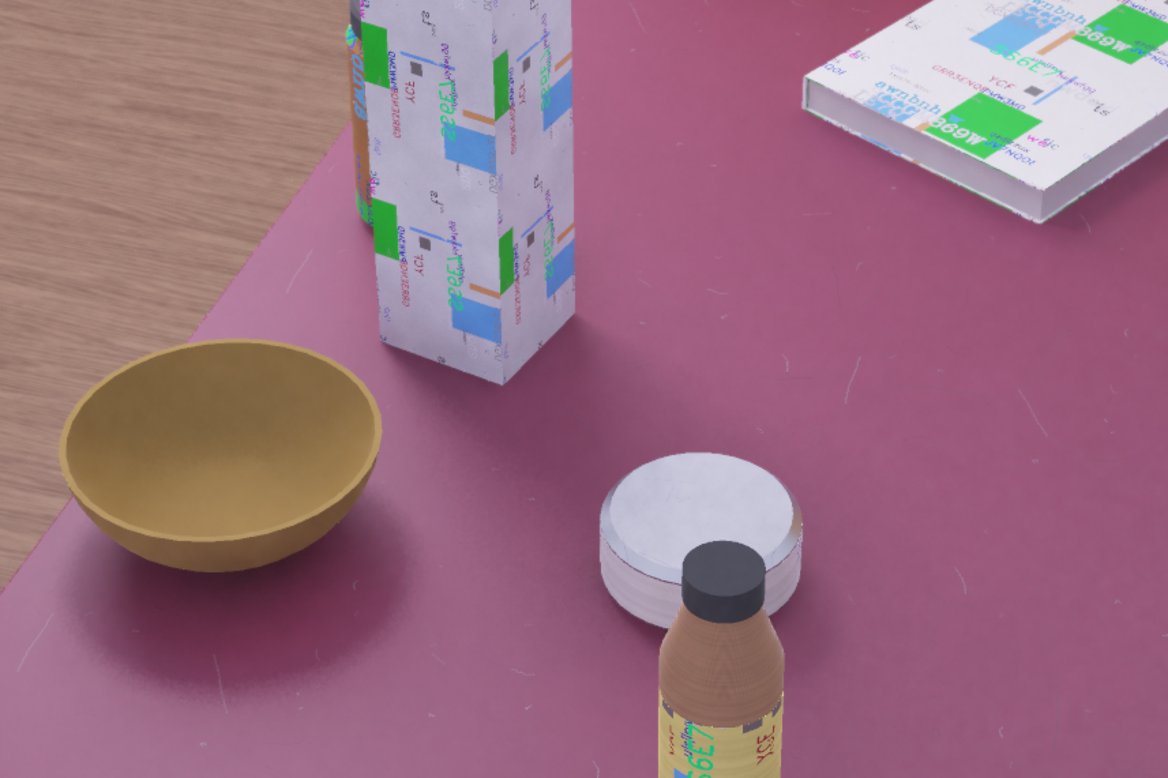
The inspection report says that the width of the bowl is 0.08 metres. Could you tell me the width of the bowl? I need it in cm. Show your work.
Real span ≈ 8.0 cm (as stated)
There's nothing to calculate: the width is 8.0 cm.
